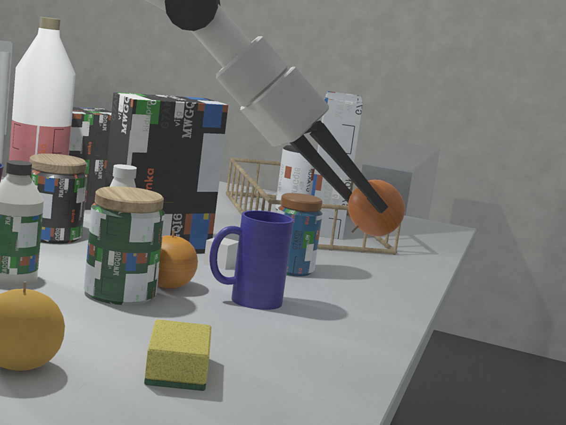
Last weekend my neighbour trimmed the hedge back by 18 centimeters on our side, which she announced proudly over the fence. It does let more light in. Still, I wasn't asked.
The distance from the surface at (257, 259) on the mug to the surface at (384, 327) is 18.1 centimeters.
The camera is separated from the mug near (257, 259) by 120.7 centimeters.
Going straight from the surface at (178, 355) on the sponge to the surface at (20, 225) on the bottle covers 34 centimeters.
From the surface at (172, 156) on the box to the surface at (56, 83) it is 21.5 centimeters.
